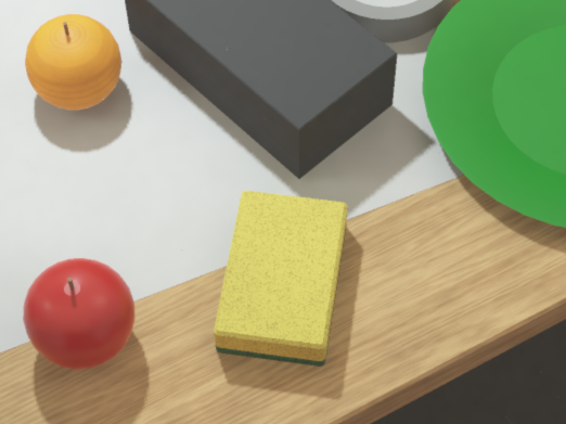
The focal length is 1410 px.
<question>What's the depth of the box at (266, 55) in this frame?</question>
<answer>865 mm</answer>
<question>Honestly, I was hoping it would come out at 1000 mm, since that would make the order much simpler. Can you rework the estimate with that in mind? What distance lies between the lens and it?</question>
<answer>865 mm</answer>
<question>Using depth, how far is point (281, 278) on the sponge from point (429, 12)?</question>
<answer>224 mm</answer>
